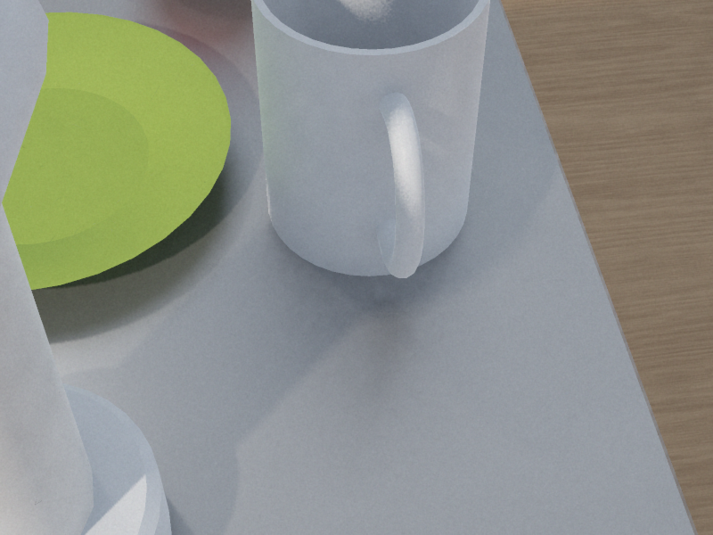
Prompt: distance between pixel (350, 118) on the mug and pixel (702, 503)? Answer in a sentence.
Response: The Euclidean distance from pixel (350, 118) on the mug to pixel (702, 503) measures 854 millimetres.

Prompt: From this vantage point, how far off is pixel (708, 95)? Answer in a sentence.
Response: In camera coordinates, pixel (708, 95) has a depth of 1512 millimetres.

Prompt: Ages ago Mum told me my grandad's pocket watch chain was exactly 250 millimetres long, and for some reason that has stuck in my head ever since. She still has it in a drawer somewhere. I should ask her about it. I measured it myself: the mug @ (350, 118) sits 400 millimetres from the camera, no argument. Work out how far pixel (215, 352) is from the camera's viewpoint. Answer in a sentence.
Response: Pixel (215, 352) sits 440 millimetres from the camera.

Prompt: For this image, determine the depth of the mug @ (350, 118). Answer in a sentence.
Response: The depth of the mug @ (350, 118) is 400 millimetres.

